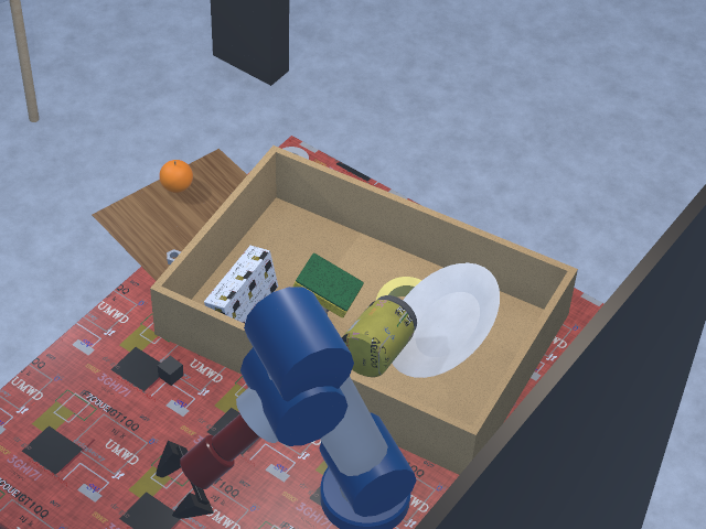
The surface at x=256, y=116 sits 4.33 meters from the camera.
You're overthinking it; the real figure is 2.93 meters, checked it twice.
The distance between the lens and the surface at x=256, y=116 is 2.93 meters.
